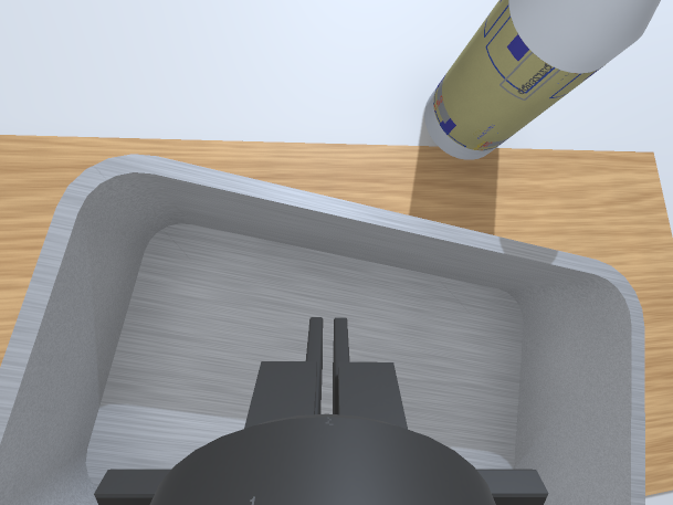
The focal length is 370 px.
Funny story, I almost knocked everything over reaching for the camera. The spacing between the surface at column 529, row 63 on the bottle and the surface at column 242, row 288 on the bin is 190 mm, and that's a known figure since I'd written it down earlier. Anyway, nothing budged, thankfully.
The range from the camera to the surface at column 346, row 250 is 214 mm.
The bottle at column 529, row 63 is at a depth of 175 mm.
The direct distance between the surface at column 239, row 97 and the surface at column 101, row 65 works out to 84 mm.
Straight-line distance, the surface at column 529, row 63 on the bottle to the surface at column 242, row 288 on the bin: 190 mm.
